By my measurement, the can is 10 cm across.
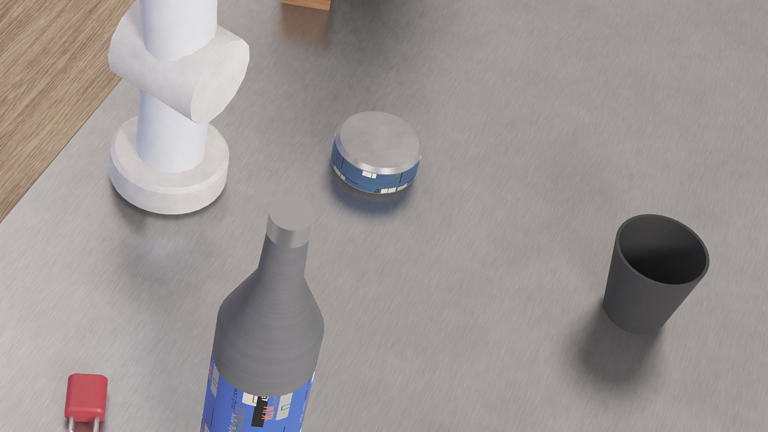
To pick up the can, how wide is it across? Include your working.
Actual size ≈ 10.0 cm (as stated)
No estimate is needed, so the answer is 10.0 cm.
